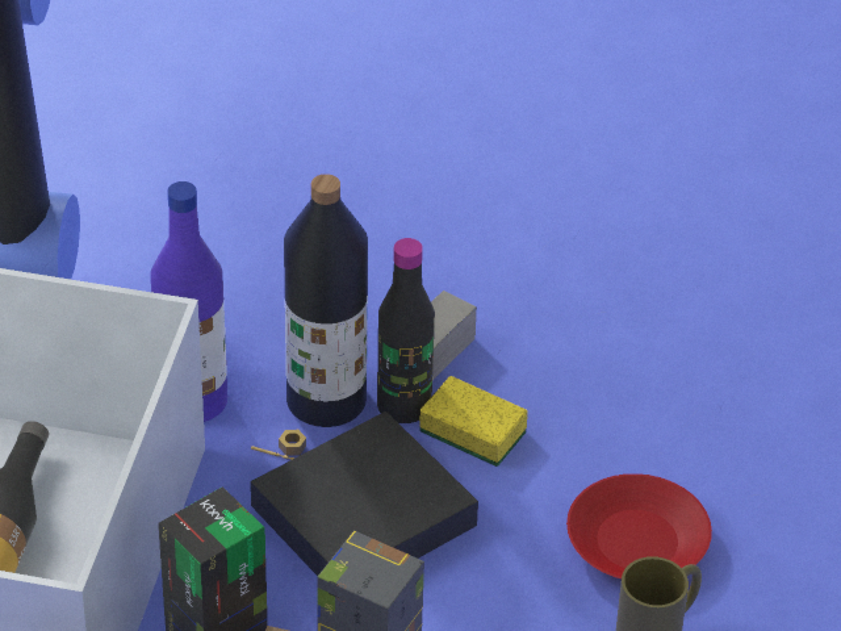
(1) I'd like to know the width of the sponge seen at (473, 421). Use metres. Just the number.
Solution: 0.07
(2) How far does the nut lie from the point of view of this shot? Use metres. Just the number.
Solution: 2.85
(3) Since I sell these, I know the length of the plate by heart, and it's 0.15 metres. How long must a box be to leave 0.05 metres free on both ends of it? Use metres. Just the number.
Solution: 0.25
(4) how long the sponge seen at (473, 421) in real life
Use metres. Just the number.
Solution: 0.11
